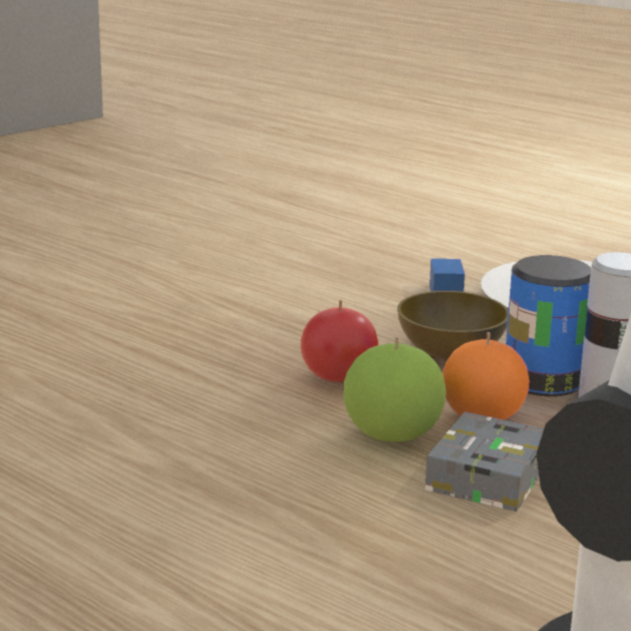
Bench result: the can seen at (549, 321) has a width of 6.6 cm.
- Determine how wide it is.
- 6.6 cm
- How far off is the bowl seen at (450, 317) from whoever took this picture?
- About 121.7 cm
